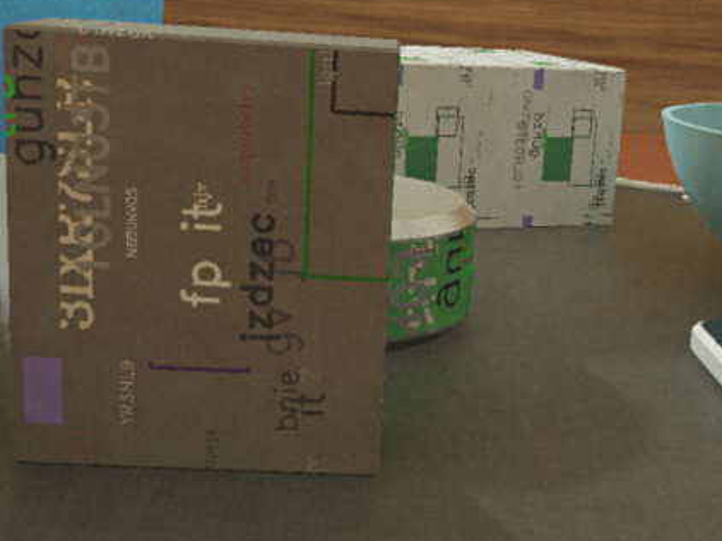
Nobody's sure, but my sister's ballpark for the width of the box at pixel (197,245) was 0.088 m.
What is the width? 0.069 m
